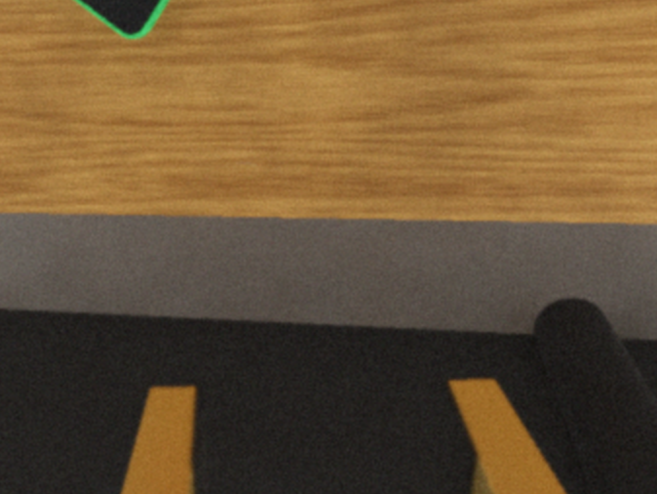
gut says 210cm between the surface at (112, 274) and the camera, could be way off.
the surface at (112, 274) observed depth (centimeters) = 109.6
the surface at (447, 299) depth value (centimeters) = 106.5
